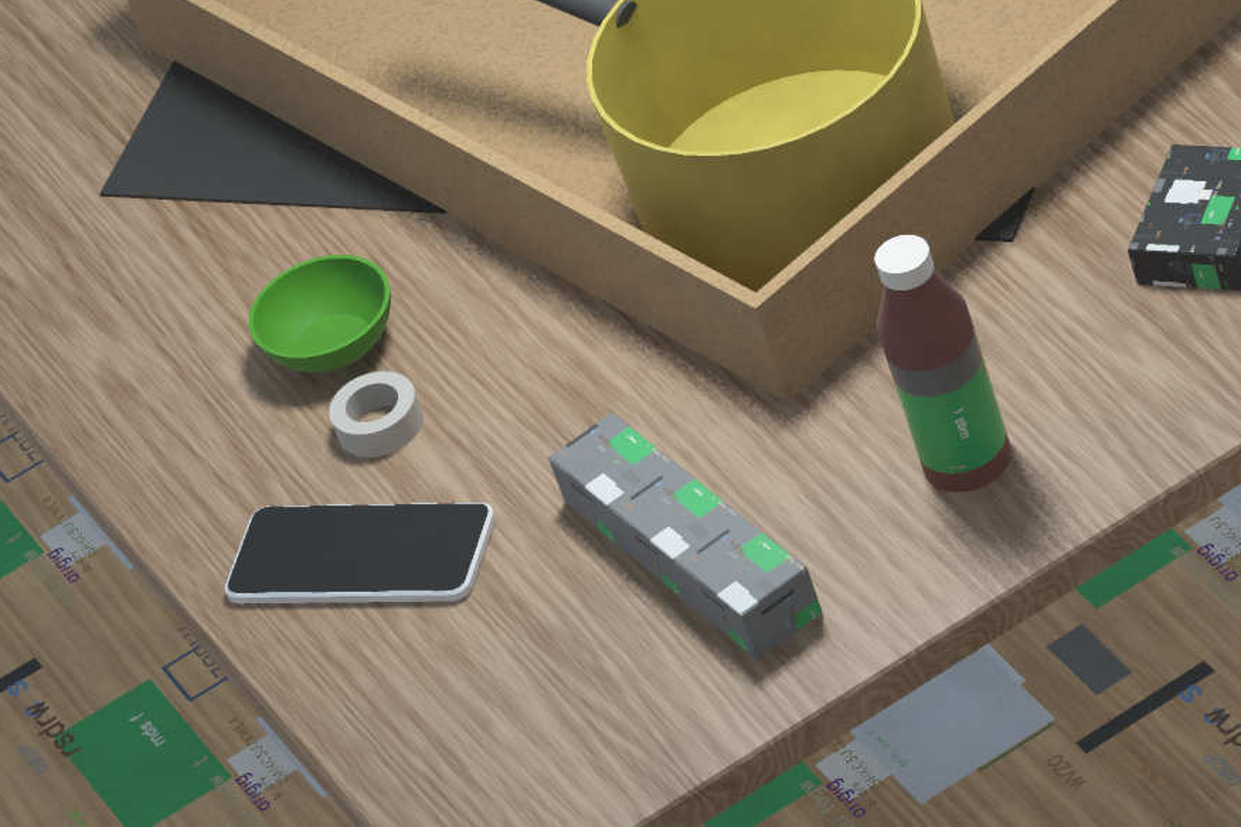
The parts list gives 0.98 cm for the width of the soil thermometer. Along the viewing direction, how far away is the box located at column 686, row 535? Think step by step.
Actual size ≈ 5.5 cm
Opposite edges: (653, 573), (716, 496)
Apparent size = √((716 - 653)² + (573 - 496)²) = 99 px
Focal length ≈ 6520 px
Distance = focal length × actual size / apparent size = 6520 × 5.5 / 99 = 362.2 cm
